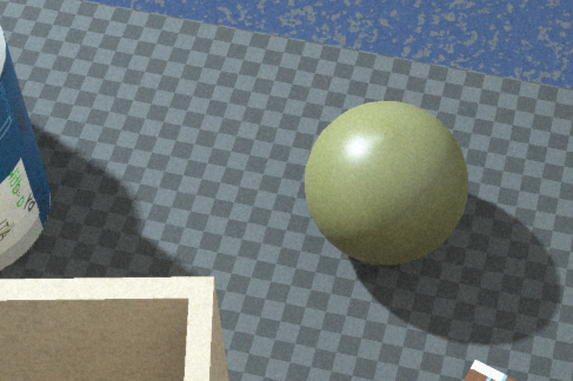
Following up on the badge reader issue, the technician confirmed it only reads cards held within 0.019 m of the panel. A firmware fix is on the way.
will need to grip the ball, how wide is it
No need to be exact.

0.06 m.

